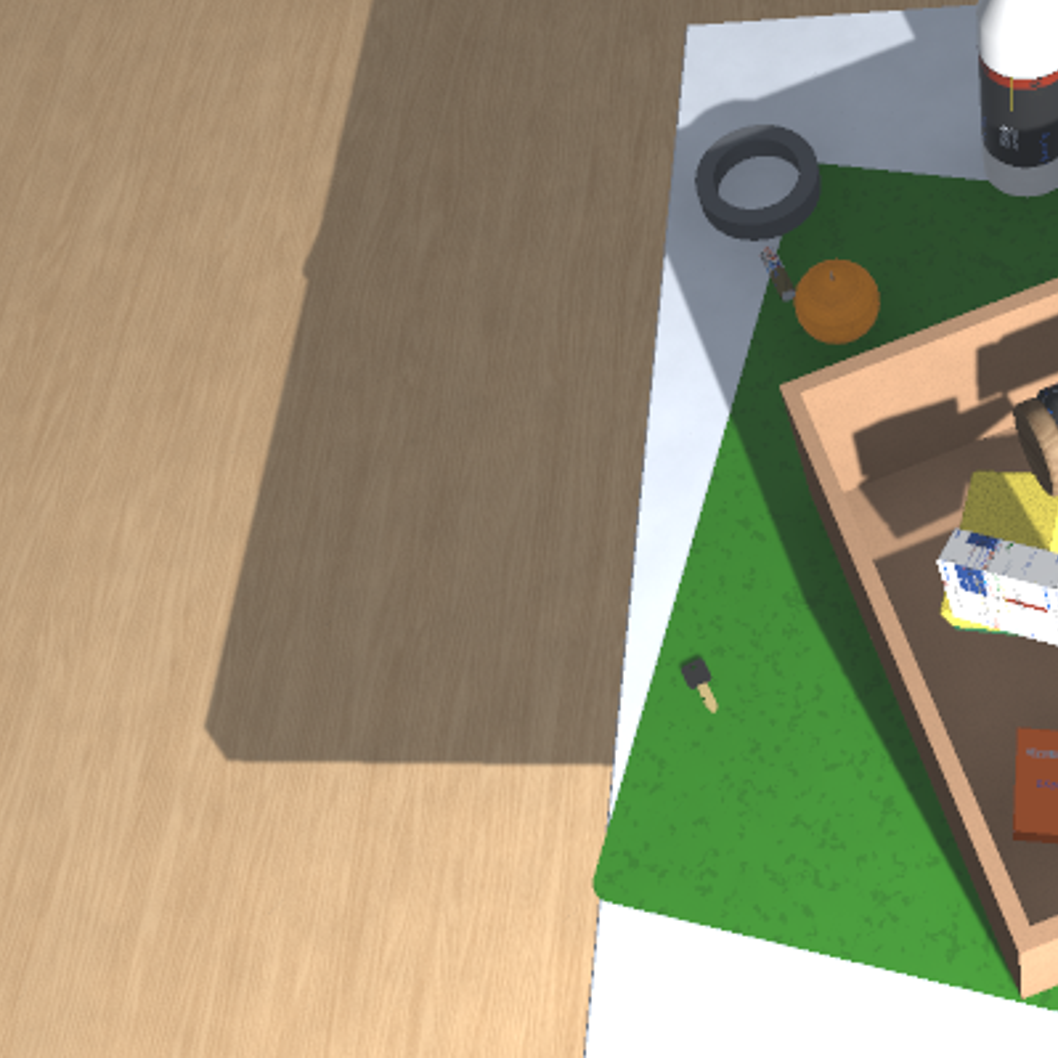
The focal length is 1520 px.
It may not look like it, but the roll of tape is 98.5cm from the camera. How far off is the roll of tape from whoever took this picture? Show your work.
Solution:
Distance from the camera ≈ 98.5 cm (from the question)
No estimate is needed, so the answer is 98.5 cm.
